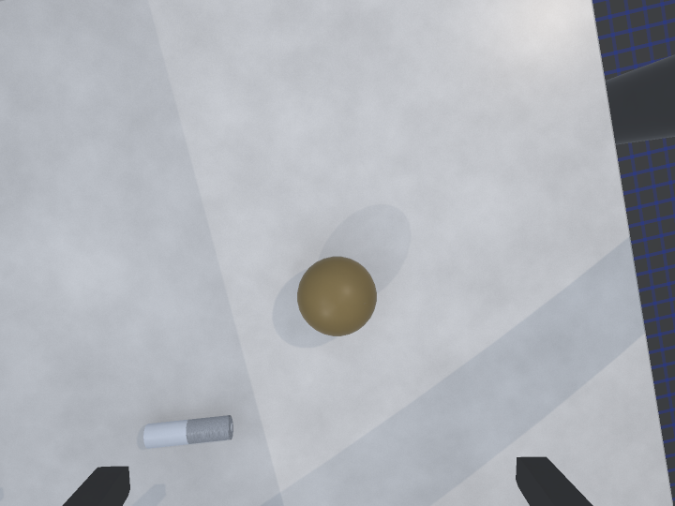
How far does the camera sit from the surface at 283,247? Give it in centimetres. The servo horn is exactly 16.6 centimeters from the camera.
around 39.5 centimeters
